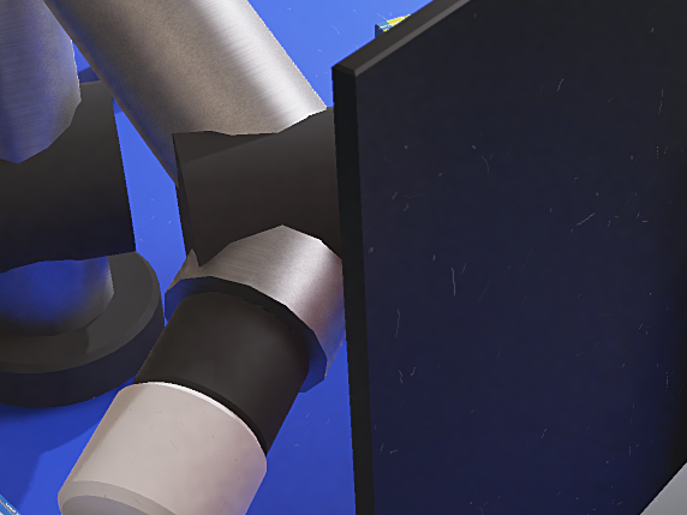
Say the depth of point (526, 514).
Roughly 59.4 cm
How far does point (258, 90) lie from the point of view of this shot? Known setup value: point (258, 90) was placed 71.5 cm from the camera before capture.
71.5 cm
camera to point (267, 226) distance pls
Roughly 68.6 cm
